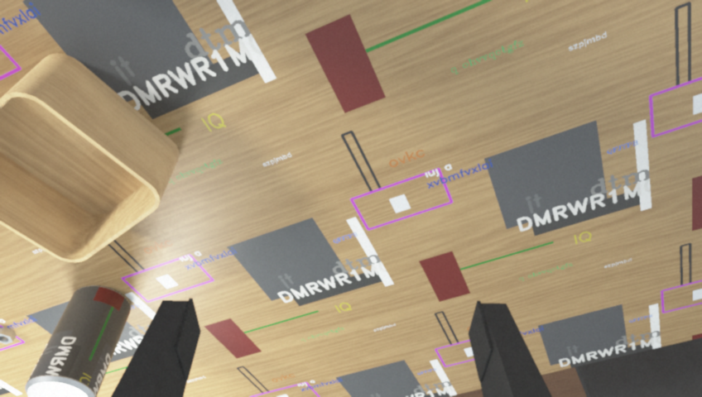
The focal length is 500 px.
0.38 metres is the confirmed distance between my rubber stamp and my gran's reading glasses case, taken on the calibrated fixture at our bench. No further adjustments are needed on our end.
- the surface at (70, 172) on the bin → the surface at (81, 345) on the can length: 0.181 metres
